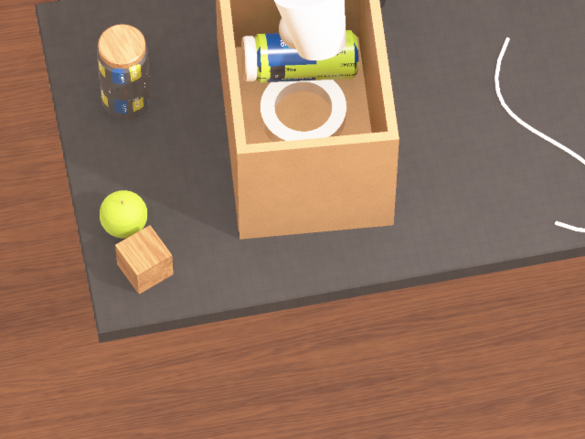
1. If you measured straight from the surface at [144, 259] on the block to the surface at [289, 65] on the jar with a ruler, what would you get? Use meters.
Around 0.33 m, point to point.
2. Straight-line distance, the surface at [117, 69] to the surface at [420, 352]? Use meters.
Approximately 1.12 m.
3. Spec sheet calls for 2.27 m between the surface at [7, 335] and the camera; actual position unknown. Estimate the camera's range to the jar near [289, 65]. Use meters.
4.09 m.
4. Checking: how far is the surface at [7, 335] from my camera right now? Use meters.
Around 5 m.
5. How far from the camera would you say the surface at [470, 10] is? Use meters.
About 4.23 m.
